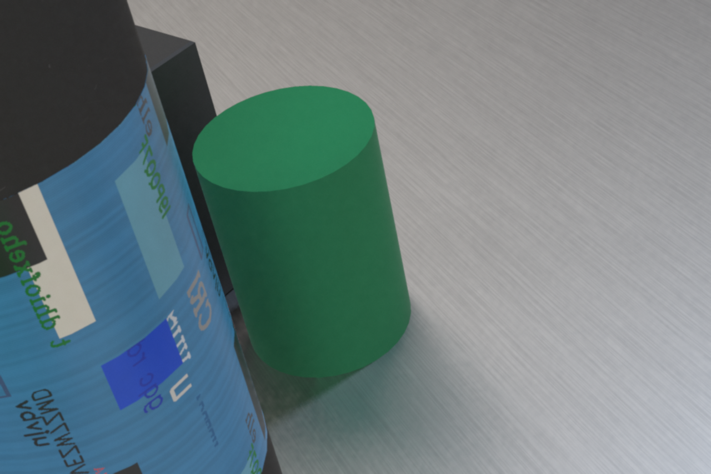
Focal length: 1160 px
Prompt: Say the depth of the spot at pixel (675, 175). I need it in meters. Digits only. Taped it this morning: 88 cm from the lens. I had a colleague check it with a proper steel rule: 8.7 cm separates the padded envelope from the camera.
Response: 0.88

